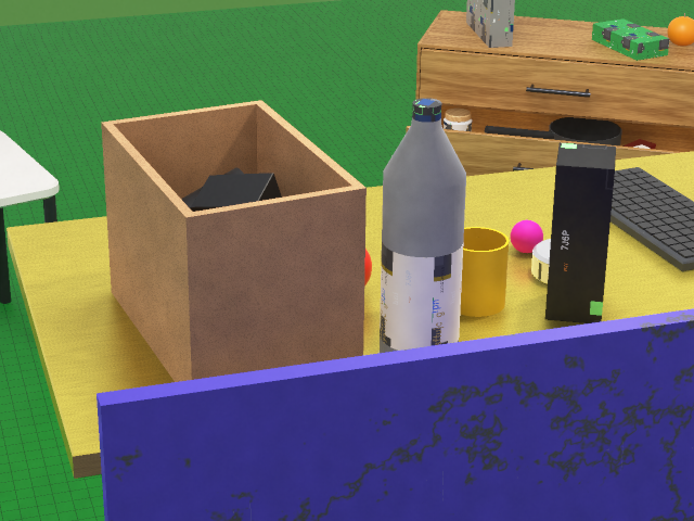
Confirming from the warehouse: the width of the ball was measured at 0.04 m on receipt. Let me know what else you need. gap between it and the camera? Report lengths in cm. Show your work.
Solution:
Real span ≈ 4.0 cm (from the question)
Edge pixels: (515, 247), (537, 225)
Apparent span = sqrt((537 - 515)^2 + (247 - 225)^2) = 31 px
Focal length ≈ 1570 px
Depth = focal length * real span / apparent span = 1570 * 4.0 / 31 = 202.6 cm
